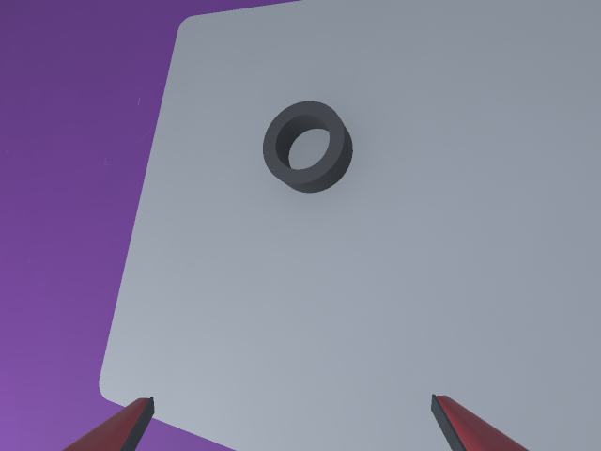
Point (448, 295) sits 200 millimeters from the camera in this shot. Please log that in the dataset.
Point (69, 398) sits 285 millimeters from the camera.
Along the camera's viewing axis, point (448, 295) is 200 millimeters out.
